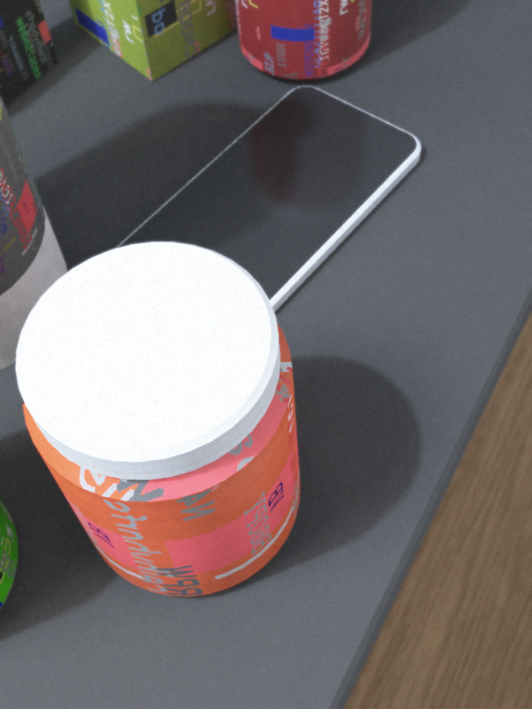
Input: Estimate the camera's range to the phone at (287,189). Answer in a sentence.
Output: The z-distance from the camera to the phone at (287,189) is 413 mm.
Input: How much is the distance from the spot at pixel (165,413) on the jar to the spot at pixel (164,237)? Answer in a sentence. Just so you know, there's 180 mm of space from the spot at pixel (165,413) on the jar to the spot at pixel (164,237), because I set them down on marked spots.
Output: Measured in 3D, the distance from the spot at pixel (165,413) on the jar to the spot at pixel (164,237) is 180 mm.
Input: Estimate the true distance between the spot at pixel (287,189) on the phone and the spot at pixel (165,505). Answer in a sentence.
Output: From the spot at pixel (287,189) on the phone to the spot at pixel (165,505) it is 207 mm.
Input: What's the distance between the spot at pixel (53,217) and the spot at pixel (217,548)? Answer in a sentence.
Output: The vector from the spot at pixel (53,217) to the spot at pixel (217,548) has a length of 209 mm.
